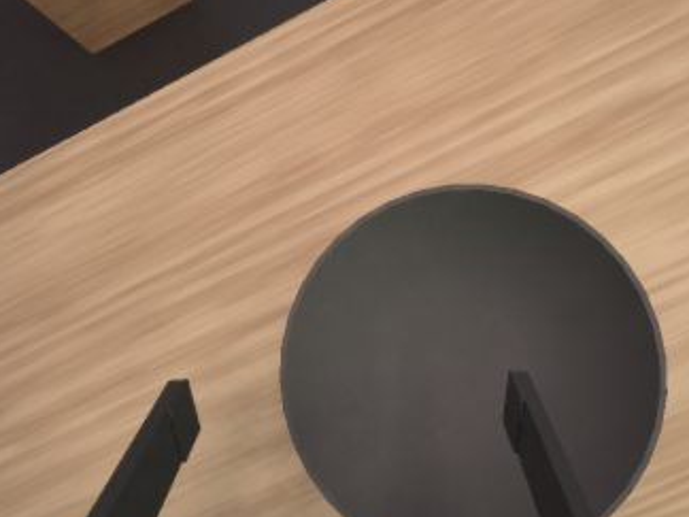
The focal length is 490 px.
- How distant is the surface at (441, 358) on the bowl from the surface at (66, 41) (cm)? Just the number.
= 168.5
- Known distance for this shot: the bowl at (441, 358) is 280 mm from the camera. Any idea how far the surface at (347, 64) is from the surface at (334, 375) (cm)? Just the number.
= 20.1
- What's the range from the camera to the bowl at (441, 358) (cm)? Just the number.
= 28
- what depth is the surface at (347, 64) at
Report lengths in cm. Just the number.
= 33.5
